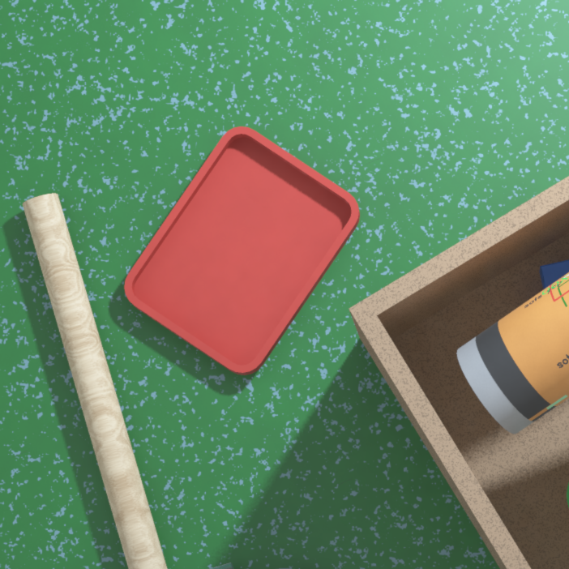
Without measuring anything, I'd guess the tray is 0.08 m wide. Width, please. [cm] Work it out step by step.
Distance from the camera ≈ 226.6 cm
Endpoints: (175, 205), (309, 295)
Size in pixels = √((309 − 175)² + (295 − 205)²) = 161 px
Focal length ≈ 3320 px
Physical size = distance from the camera × size in pixels ÷ focal length = 226.6 × 161 ÷ 3320 = 11.0 cm
